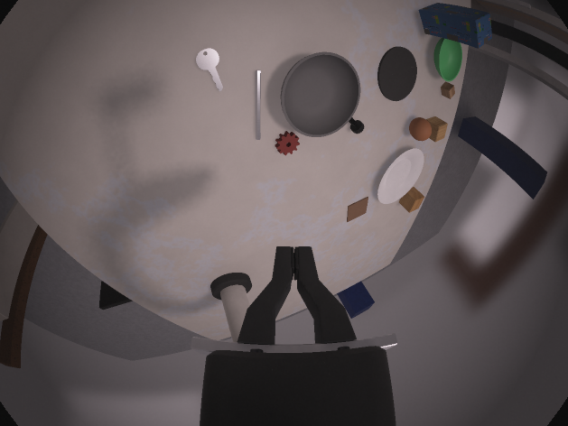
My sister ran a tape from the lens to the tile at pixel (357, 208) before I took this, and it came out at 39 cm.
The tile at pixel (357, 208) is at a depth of 39 cm.
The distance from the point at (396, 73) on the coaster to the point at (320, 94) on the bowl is 12.6 cm.
